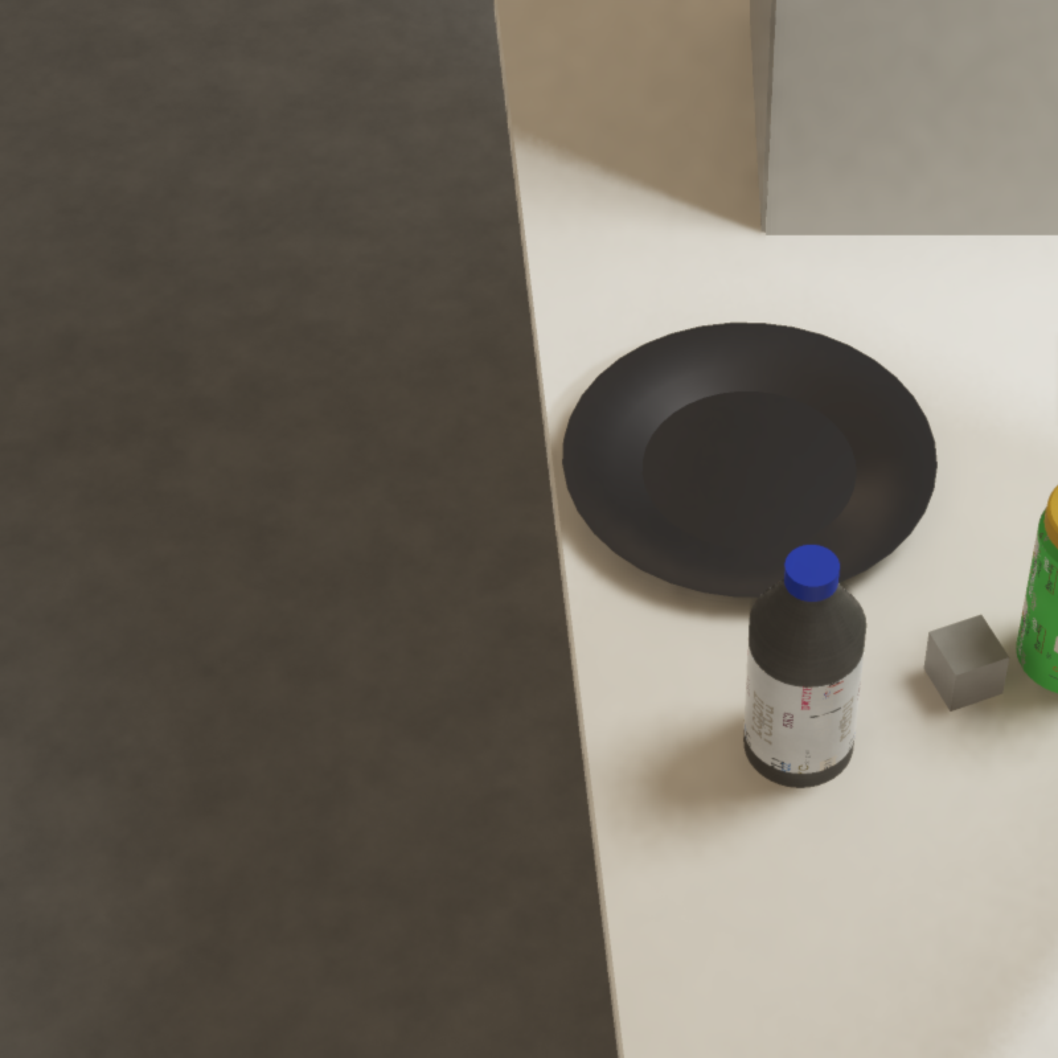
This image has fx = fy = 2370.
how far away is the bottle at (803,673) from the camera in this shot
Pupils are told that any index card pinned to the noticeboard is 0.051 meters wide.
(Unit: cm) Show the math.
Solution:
Physical span ~ 6.4 cm
Edge pixels: (748, 663), (861, 669)
Span in pixels = sqrt((861 - 748)**2 + (669 - 663)**2) = 113 px
Distance = focal length * physical span / span in pixels = 2370 * 6.4 / 113 = 134.2 cm
